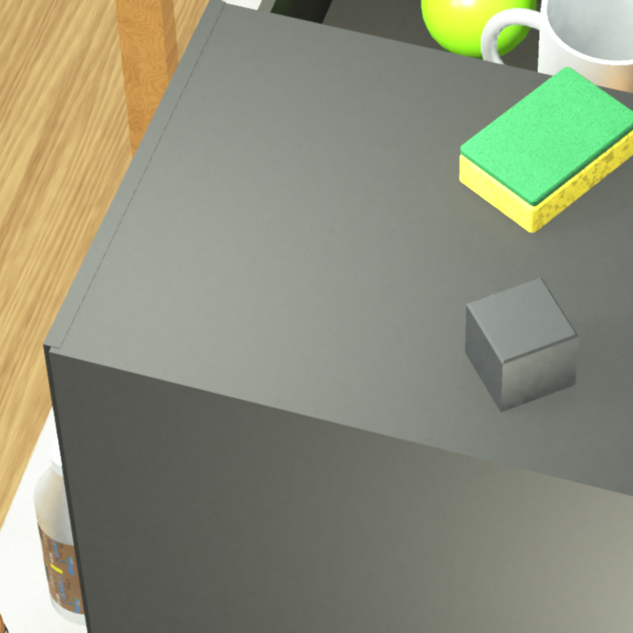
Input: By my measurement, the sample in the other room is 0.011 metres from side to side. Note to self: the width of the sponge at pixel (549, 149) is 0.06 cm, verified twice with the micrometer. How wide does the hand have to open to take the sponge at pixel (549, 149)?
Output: I think there's been a mix-up: it looks like 0.06 metres, not 0.06 cm.
